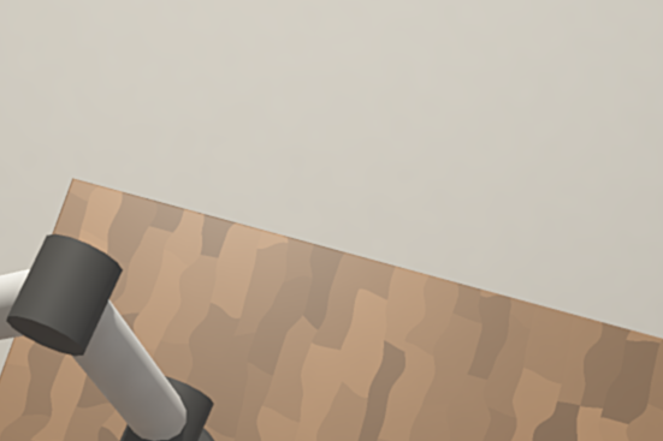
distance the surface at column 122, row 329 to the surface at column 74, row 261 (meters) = 0.1
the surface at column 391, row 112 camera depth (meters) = 2.84
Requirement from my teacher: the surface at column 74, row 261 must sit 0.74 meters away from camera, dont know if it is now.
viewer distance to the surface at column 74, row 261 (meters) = 1.35
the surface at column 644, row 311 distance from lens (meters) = 2.73
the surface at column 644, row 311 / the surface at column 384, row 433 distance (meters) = 1.03
